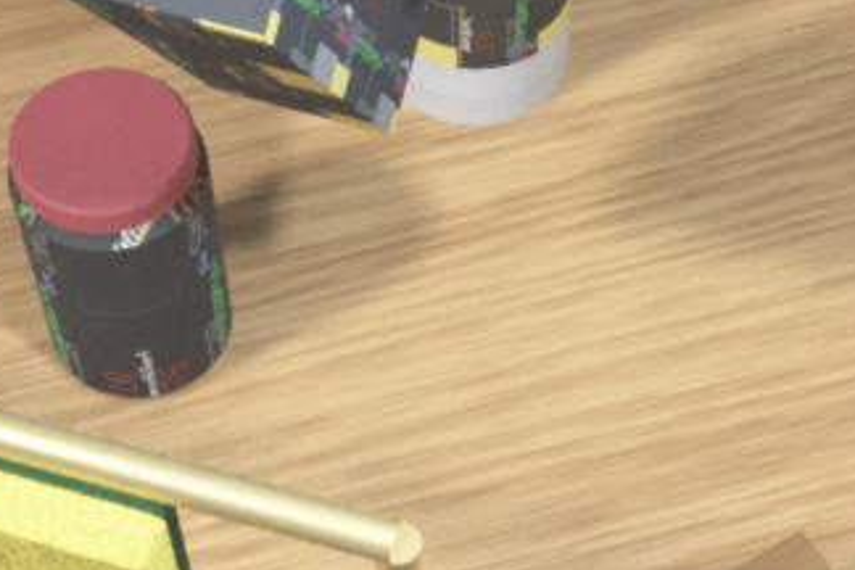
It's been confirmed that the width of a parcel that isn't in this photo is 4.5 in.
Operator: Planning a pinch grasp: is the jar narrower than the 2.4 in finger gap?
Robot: No.
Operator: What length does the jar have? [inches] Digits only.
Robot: 5.7
